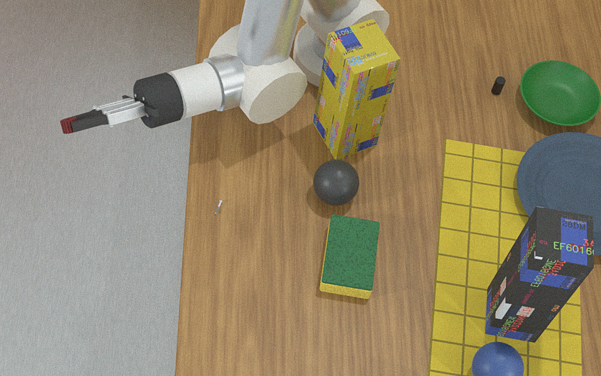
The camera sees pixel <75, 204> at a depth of 86.6 inches.
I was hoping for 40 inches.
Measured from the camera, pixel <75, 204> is 86.6 inches away.
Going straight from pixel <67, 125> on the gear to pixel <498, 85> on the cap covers 26.6 inches.
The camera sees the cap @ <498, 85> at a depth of 57.9 inches.
